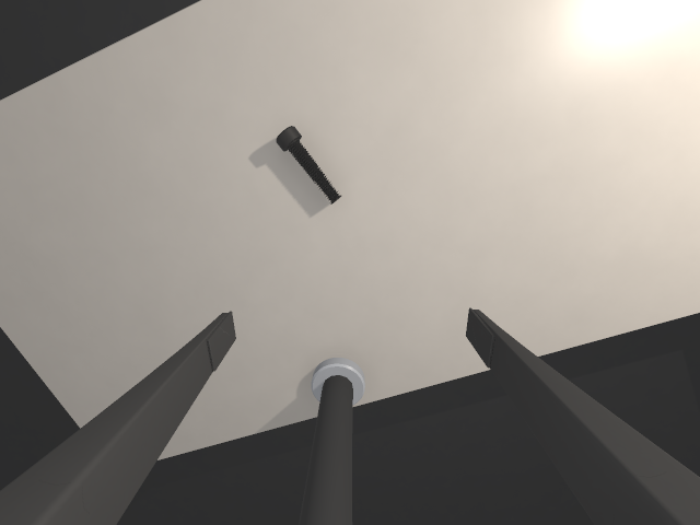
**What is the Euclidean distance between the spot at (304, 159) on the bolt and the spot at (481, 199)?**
24.7 centimetres

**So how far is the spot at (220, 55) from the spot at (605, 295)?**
63.3 centimetres

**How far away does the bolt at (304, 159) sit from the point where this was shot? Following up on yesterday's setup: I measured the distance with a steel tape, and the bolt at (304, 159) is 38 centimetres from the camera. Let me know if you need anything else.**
38 centimetres

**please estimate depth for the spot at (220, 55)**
36.9 centimetres

